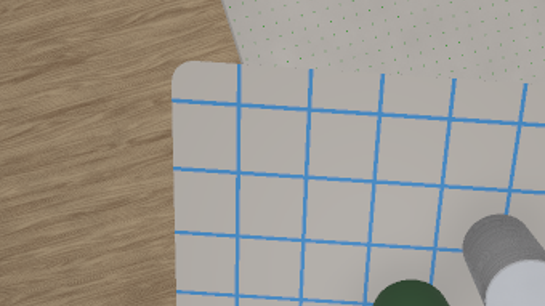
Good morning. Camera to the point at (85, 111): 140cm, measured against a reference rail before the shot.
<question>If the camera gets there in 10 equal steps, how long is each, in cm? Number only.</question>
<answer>14</answer>
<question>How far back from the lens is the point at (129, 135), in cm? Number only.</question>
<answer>139.9</answer>
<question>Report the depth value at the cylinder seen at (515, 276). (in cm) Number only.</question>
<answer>36.7</answer>
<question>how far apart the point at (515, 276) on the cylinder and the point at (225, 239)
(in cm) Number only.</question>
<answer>23.7</answer>
